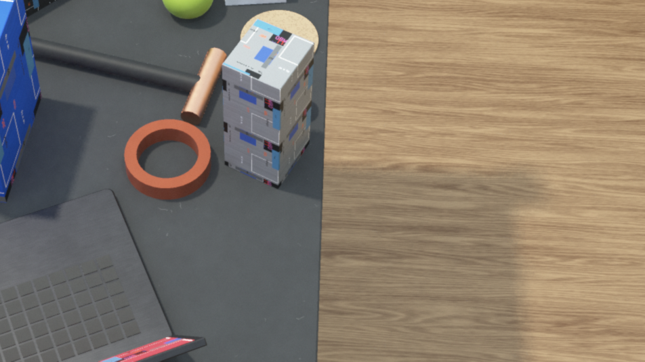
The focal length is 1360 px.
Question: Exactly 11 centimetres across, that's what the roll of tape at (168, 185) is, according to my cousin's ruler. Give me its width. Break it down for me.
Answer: True size ≈ 11.0 cm (from the question)
There's nothing to calculate: the width is 11.0 cm.
